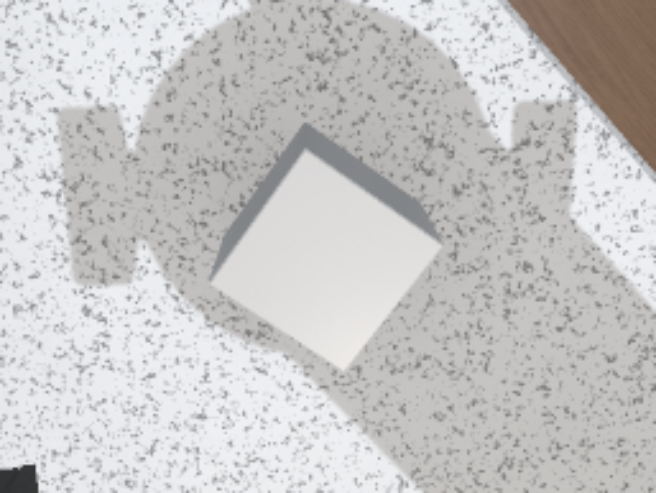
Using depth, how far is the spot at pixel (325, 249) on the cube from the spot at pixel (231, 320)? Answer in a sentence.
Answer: The distance is about 5.1 centimeters.
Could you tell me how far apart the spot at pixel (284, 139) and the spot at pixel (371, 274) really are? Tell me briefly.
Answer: Close to 4.5 centimeters.
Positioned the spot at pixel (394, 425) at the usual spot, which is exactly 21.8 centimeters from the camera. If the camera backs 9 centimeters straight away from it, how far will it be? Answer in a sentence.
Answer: It works out to 30.8 centimeters.
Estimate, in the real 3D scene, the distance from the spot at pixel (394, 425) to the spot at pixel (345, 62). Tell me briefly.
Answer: 9.5 centimeters
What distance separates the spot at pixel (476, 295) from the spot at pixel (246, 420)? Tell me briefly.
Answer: Straight line: 6.8 centimeters.
